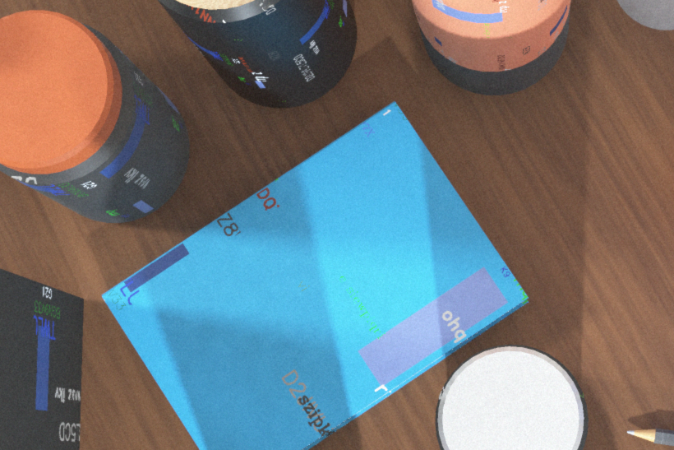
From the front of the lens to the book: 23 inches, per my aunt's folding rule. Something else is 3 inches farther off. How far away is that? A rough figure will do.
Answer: It works out to 26 inches.
